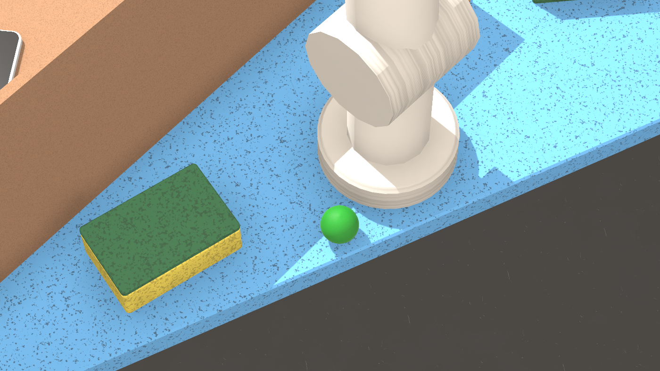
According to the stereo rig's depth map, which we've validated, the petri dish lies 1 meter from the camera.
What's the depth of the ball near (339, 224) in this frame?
About 1.36 meters
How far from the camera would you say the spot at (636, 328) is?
About 2.35 meters
